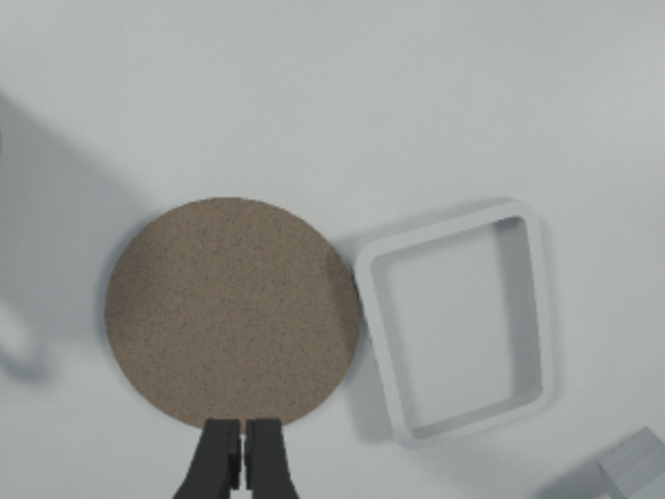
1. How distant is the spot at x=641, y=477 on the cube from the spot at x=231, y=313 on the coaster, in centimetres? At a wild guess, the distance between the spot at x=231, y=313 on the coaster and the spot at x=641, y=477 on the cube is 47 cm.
21.1
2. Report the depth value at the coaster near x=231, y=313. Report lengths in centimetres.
18.8
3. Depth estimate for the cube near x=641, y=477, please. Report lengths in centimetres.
20.7
